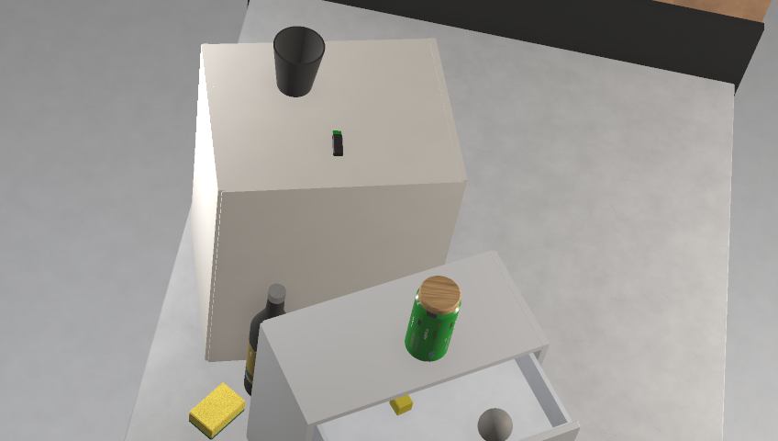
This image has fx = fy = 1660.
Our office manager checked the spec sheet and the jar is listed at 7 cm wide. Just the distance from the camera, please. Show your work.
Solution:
True size ≈ 7.0 cm (from the question)
Endpoints: (411, 313), (454, 324)
Size in pixels = √((454 - 411)² + (324 - 313)²) = 44 px
Depth = focal length × true size / size in pixels = 1660 × 7.0 / 44 = 264.1 cm
